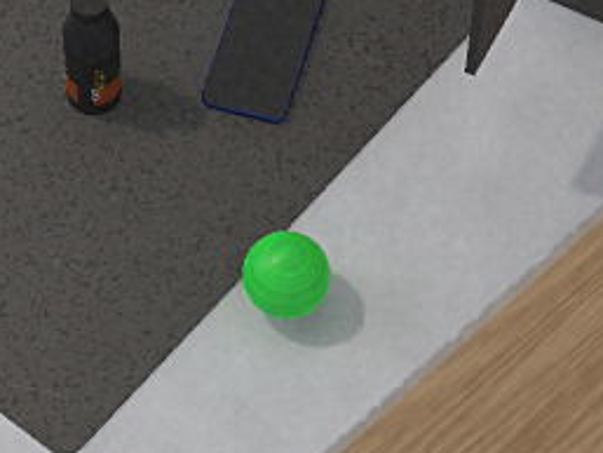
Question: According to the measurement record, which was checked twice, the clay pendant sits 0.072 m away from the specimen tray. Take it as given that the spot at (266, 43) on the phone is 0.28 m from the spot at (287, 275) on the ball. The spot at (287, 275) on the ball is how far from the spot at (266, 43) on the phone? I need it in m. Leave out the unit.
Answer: 0.28

